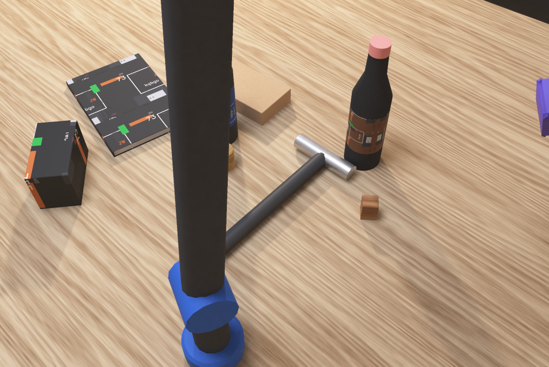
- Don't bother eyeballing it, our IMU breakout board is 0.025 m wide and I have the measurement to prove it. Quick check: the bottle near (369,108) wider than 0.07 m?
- no
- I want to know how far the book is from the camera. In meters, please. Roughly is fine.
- About 1.01 m.
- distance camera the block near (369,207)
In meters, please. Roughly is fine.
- 0.83 m, roughly.
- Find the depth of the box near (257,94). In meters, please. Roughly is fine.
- Approximately 1 m.
